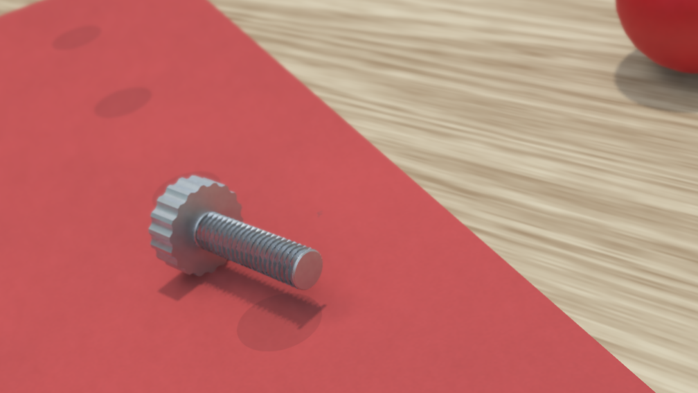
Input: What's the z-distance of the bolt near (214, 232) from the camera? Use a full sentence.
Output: The bolt near (214, 232) has a depth from the camera of 20.6 centimeters.
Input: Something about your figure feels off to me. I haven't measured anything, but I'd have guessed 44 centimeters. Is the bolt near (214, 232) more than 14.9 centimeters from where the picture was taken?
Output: yep
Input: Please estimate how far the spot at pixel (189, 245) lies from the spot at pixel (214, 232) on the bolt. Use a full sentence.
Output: Measured point to point, the spot at pixel (214, 232) on the bolt and the spot at pixel (189, 245) are 0.7 centimeters apart.
